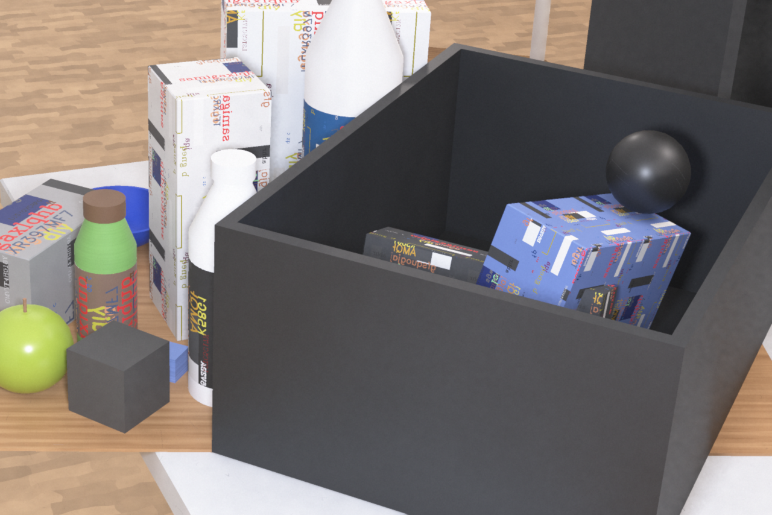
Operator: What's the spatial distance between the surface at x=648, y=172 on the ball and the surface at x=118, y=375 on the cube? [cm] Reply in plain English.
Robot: Roughly 40 cm.
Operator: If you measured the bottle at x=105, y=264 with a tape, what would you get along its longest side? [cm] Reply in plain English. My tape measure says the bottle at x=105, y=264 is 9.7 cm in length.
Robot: 9.7 cm end to end.
